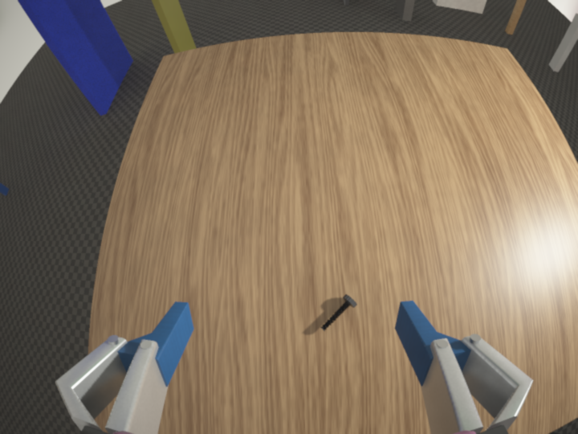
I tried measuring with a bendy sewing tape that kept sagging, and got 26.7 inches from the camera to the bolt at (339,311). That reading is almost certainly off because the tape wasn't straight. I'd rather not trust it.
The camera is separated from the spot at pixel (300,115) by 18.6 inches.
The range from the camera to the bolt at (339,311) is 12.9 inches.
